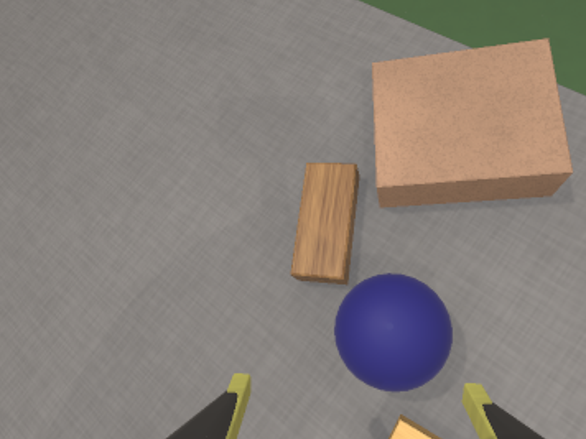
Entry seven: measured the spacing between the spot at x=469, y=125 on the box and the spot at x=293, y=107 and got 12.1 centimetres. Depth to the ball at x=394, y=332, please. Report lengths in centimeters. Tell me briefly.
The camera is 16.7 centimetres from the ball at x=394, y=332.
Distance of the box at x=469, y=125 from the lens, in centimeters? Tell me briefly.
21.4 centimetres.
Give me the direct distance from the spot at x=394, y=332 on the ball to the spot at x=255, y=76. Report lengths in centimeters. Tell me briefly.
Straight line: 21.5 centimetres.
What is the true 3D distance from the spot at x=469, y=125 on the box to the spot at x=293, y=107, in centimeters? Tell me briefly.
12.1 centimetres
